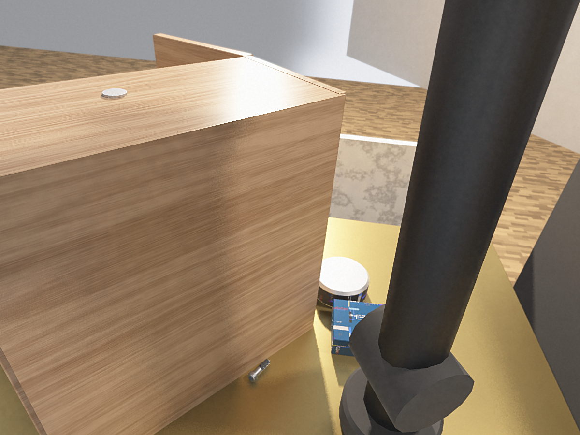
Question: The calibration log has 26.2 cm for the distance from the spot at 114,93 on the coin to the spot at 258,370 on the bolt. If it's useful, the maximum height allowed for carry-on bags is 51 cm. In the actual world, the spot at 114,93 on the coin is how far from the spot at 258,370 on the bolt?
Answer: 26.2 cm

